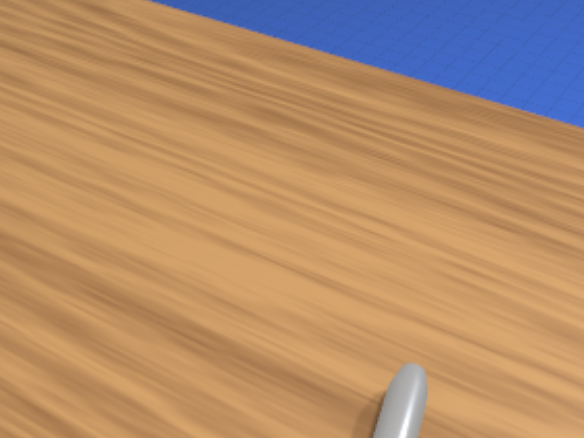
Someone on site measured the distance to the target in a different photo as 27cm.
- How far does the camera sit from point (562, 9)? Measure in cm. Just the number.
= 195.5
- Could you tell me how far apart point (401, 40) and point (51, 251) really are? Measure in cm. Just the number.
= 163.4
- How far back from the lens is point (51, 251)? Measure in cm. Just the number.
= 29.9
